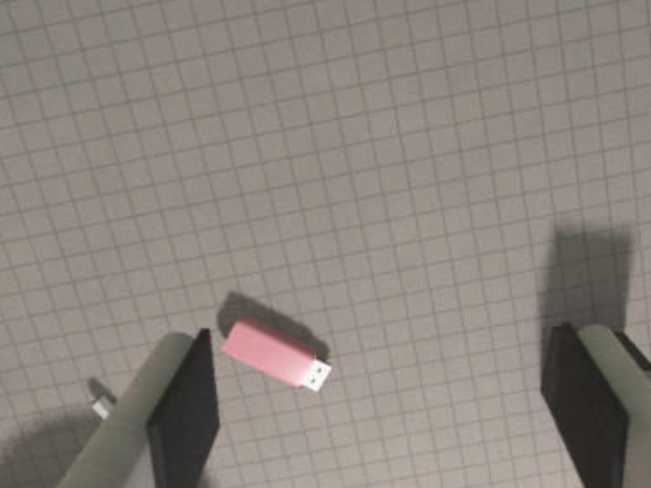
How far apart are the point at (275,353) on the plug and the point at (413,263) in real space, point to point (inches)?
approximately 2.9 inches
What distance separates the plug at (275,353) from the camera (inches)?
approximately 10.9 inches
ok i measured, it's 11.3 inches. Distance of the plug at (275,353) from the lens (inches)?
11.3 inches
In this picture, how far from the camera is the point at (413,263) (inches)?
approximately 10.9 inches
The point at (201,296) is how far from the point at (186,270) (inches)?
approximately 0.6 inches
